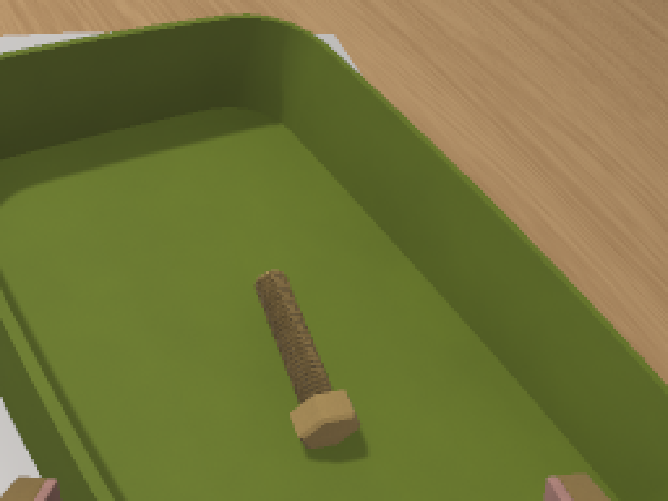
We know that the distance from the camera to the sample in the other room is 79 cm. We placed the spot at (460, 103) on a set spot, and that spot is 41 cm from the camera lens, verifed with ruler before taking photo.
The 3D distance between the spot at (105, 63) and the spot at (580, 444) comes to 22.9 cm.
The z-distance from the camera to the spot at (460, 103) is 41 cm.
